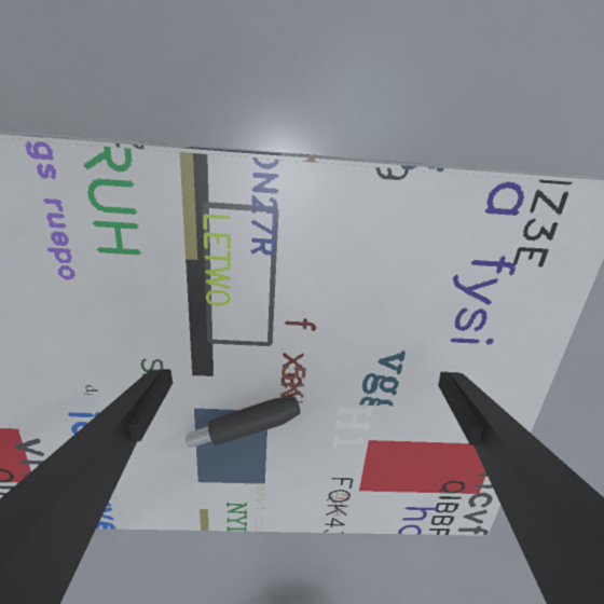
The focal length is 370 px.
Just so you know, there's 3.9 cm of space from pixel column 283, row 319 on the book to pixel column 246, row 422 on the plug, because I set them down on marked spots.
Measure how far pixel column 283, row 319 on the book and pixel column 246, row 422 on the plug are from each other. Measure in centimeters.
3.9 cm
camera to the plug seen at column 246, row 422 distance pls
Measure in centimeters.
~13.1 cm
